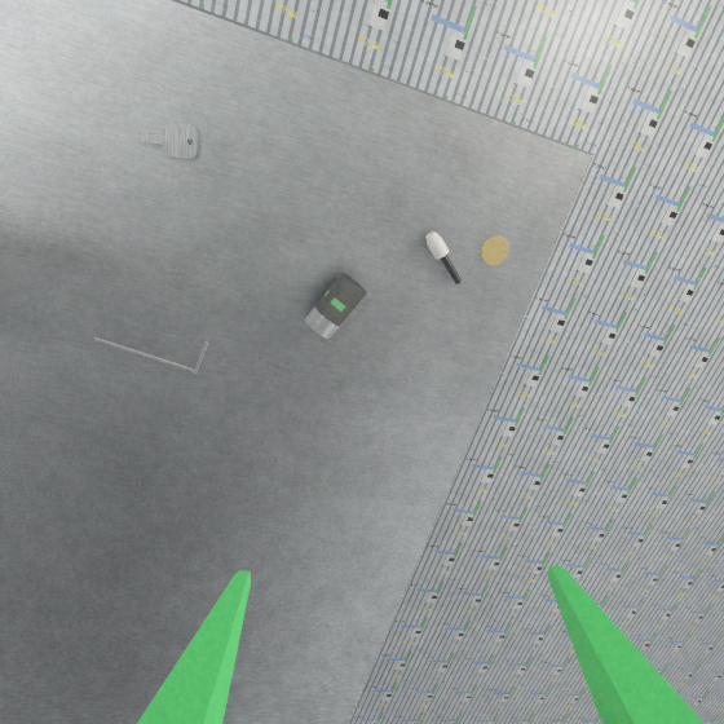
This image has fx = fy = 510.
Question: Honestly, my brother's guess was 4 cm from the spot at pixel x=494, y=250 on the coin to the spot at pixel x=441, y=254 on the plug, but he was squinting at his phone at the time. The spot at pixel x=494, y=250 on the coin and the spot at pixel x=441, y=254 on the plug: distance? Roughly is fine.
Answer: approximately 5 cm

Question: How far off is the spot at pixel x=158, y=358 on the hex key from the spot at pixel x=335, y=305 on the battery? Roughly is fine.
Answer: approximately 15 cm

